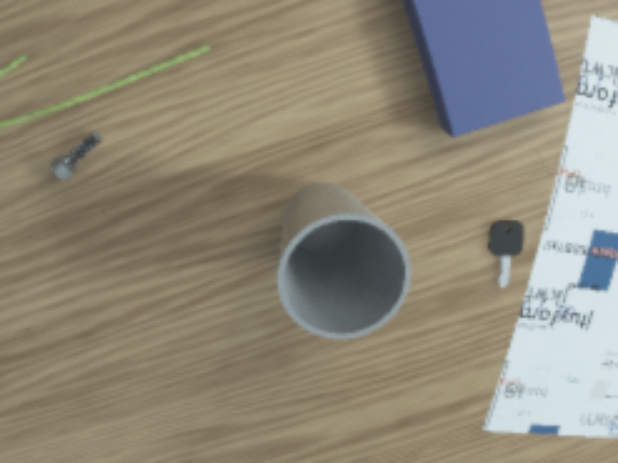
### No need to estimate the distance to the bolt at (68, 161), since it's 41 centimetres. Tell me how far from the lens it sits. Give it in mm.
It's 410mm away.

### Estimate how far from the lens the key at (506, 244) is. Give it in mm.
That's 466mm.

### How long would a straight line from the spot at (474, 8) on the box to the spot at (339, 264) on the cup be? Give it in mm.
Straight line: 168mm.

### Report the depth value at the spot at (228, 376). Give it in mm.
480mm.

